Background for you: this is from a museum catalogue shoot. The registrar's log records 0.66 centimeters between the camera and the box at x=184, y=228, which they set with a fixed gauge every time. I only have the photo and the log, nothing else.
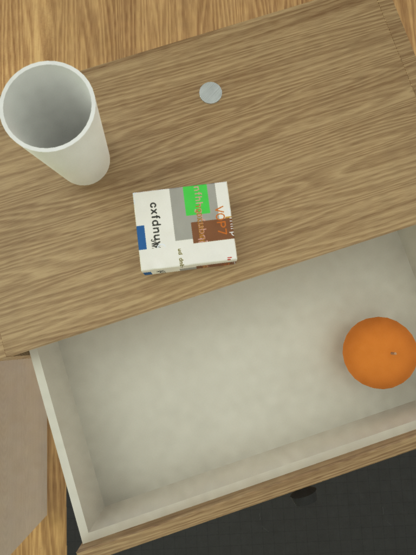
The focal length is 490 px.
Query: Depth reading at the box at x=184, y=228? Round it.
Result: Roughly 44 centimeters. The 0.66 centimeters figure must have the wrong number or unit.
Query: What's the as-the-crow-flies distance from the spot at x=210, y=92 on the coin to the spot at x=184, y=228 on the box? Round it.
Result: Approximately 15 centimeters
